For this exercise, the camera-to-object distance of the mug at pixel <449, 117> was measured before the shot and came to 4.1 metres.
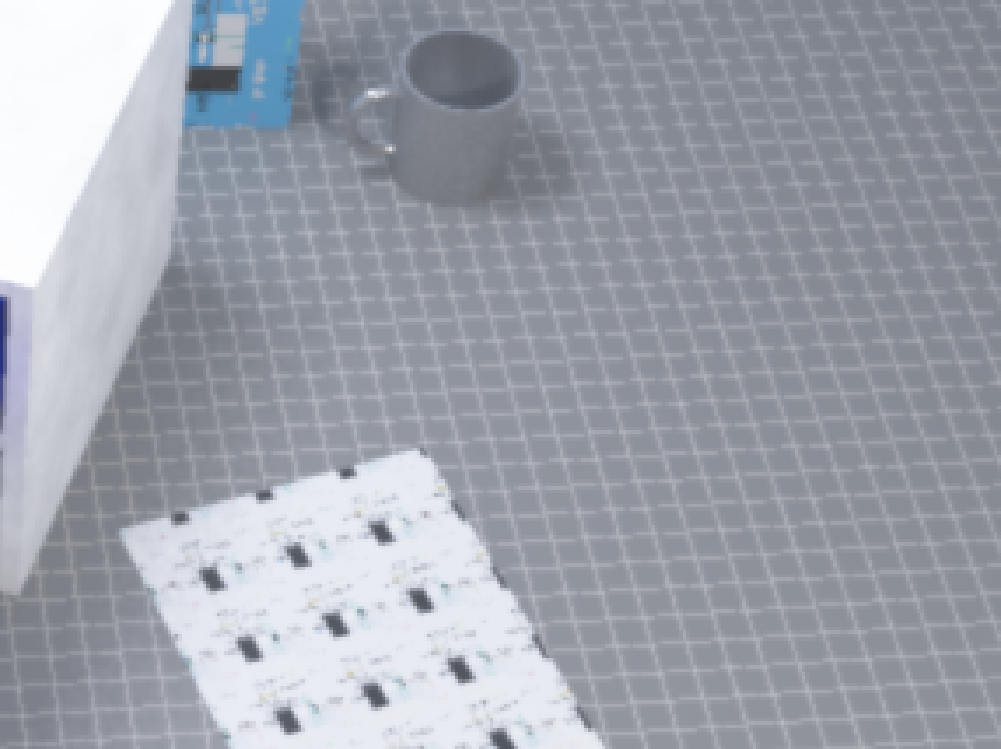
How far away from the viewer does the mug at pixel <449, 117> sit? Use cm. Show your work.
Distance from the camera = 410.0 cm (your figure)
There's nothing to calculate: the depth is 410.0 cm.
